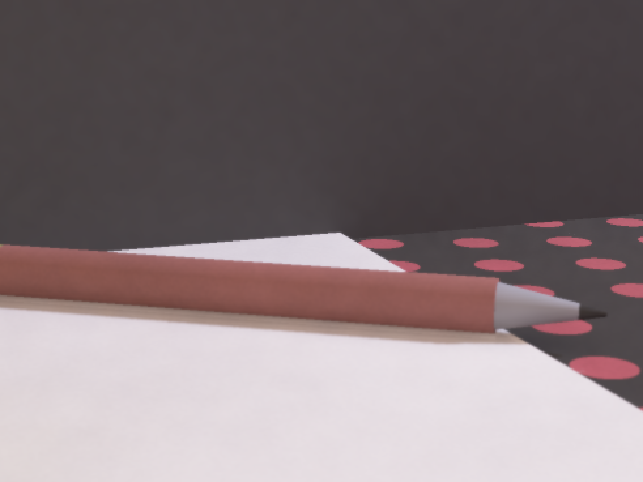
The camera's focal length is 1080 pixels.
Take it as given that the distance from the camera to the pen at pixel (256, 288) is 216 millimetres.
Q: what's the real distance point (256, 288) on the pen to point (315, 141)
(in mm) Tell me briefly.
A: Straight-line distance, point (256, 288) on the pen to point (315, 141): 88 millimetres.
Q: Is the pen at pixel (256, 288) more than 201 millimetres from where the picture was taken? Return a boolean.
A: true
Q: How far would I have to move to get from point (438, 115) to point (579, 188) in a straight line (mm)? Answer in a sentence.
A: A straight line from point (438, 115) to point (579, 188) would be 57 millimetres long.
